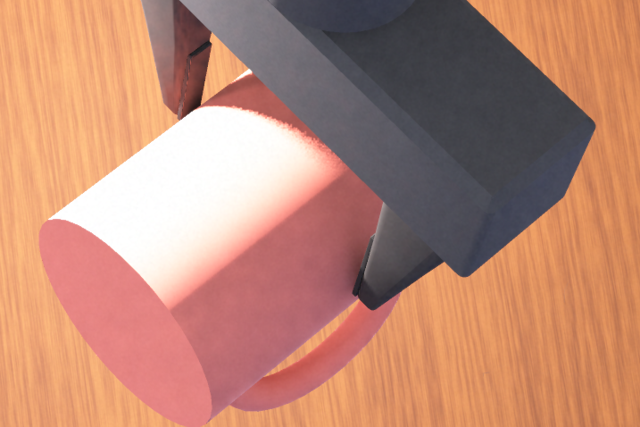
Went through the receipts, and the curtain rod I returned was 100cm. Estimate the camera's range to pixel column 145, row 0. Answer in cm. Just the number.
70.1
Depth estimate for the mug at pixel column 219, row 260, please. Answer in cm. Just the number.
69.1
